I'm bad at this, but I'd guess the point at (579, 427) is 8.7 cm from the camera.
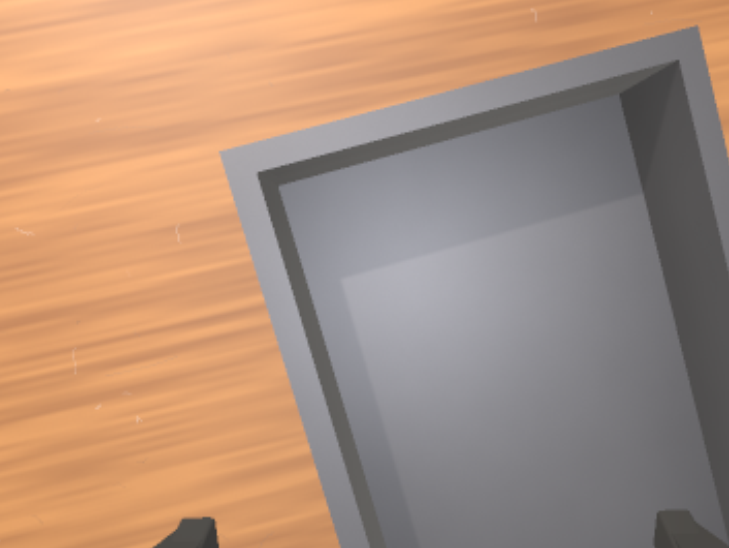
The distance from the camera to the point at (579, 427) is 24.8 cm.
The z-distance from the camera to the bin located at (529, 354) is 24.7 cm.
